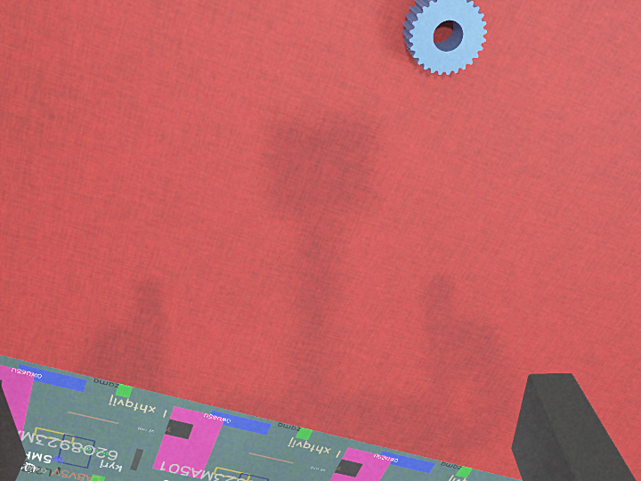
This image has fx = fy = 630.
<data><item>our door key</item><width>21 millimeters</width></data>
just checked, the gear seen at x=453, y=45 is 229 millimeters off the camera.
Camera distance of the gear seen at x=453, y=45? It's 229 millimeters.
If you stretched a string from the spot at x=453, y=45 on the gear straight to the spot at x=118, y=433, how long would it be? 1106 millimeters
